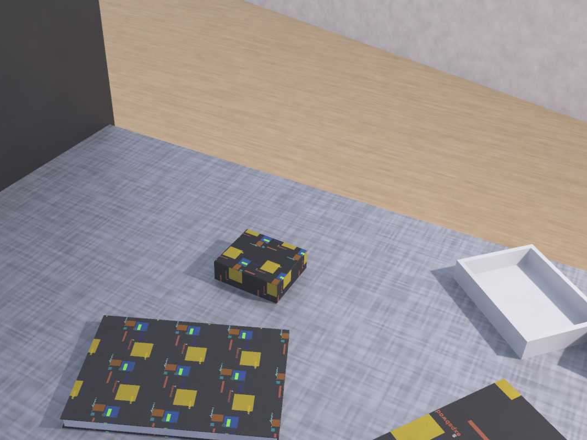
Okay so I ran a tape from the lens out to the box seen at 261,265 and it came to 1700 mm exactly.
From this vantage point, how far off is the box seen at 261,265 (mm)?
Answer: 1700 mm
